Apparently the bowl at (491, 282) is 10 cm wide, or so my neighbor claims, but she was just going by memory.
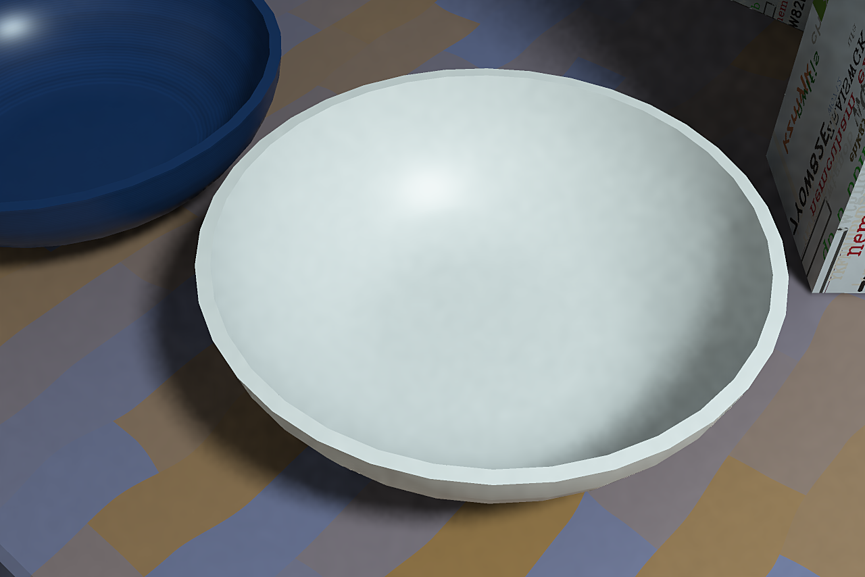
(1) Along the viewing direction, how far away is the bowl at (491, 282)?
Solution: About 24 cm.
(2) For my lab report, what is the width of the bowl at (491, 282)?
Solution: About 12 cm.
